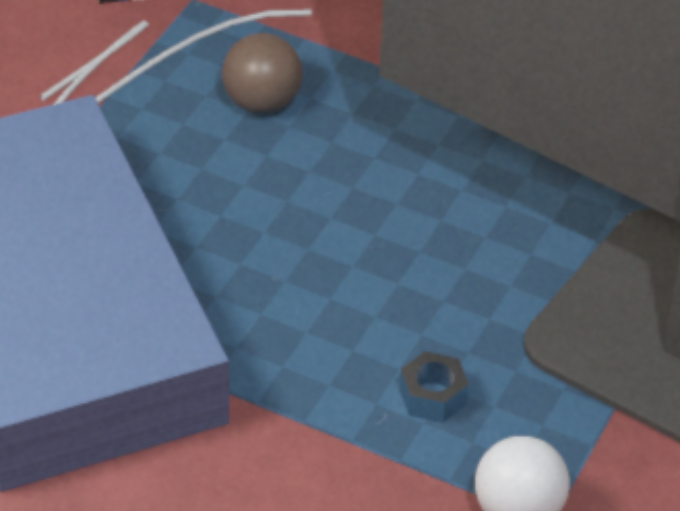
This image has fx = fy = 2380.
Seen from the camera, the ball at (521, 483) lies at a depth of 4.6 feet.
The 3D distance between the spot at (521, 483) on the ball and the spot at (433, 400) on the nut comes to 0.3 feet.
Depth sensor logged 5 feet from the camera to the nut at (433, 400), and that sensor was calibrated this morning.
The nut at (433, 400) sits 5 feet from the camera.
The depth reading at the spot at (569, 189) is 5.5 feet.
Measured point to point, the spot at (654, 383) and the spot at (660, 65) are 0.7 feet apart.
